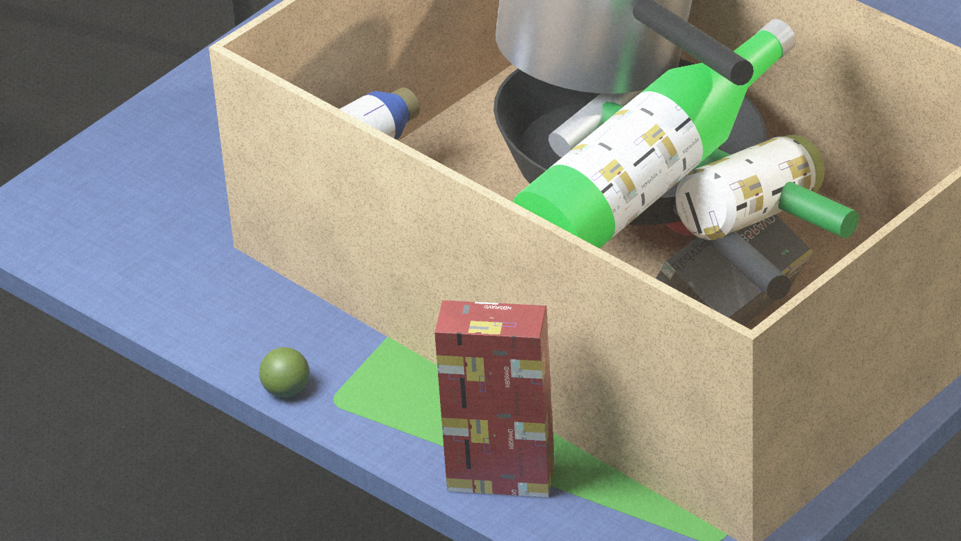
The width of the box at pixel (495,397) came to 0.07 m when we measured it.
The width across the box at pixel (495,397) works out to 0.07 m.
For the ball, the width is 0.03 m.
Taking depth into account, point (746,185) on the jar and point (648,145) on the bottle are 0.08 m apart.
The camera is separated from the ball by 2.22 m.
